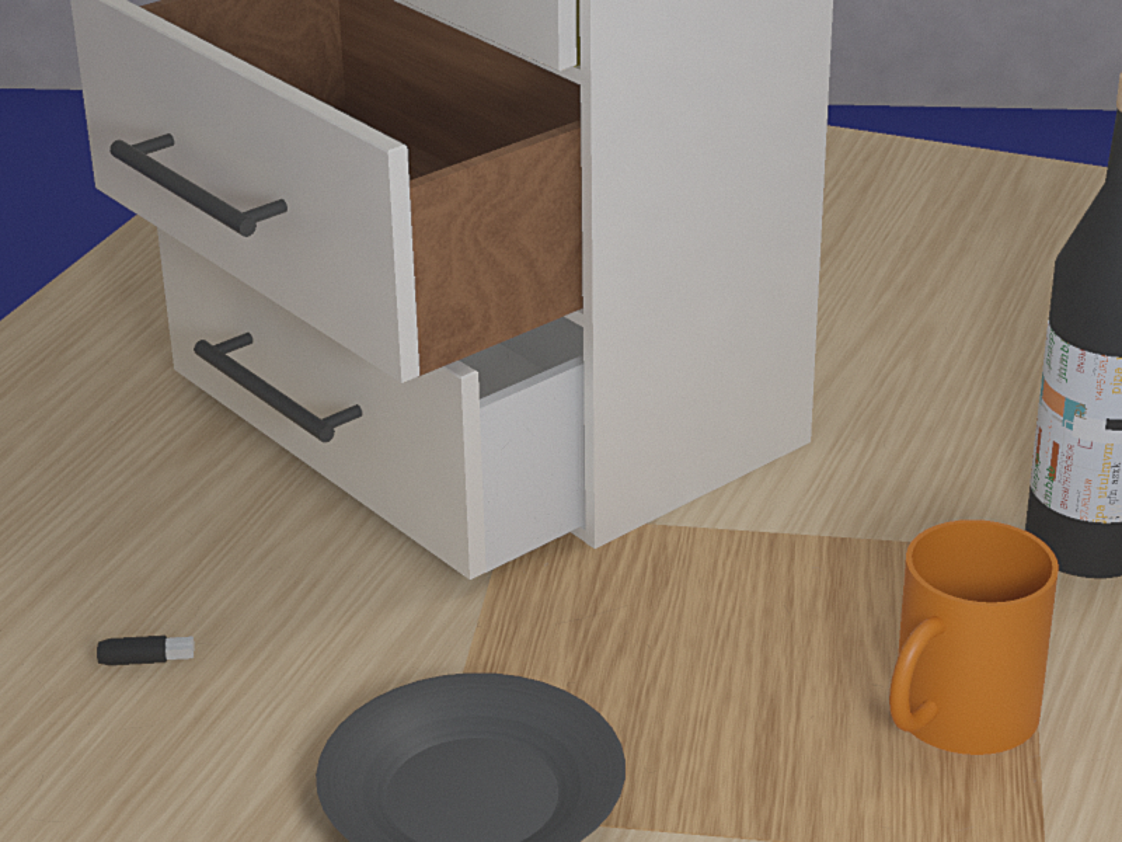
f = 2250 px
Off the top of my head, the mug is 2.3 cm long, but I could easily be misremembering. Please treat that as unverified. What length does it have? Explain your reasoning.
Distance from the camera ≈ 119.7 cm
Edge pixels: (958, 753), (987, 520)
Apparent size = sqrt((987 - 958)^2 + (753 - 520)^2) = 235 px
Physical size = distance from the camera * apparent size / focal length = 119.7 * 235 / 2250 = 12.5 cm
